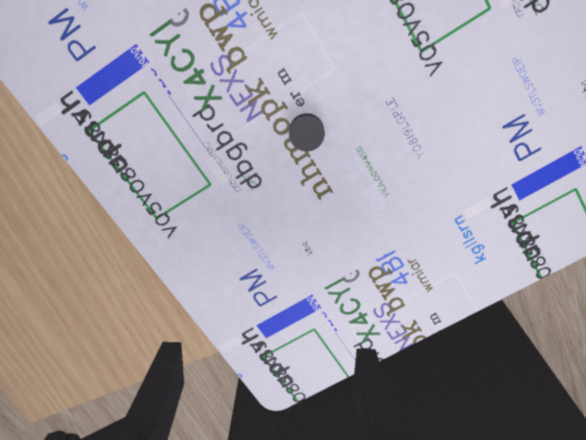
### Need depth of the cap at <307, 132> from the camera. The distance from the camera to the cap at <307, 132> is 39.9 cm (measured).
39.9 cm.

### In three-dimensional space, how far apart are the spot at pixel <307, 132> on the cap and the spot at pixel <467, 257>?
17.2 cm.

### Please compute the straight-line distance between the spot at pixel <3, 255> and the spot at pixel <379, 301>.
32.3 cm.

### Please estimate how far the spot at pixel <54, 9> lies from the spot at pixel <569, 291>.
120.9 cm.

